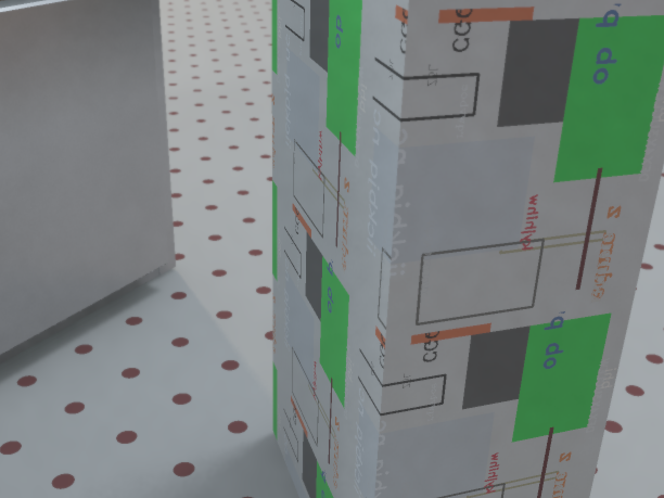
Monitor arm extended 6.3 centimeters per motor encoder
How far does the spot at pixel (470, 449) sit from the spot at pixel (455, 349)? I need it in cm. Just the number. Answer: 3
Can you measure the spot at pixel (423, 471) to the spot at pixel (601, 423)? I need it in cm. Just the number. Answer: 4.7
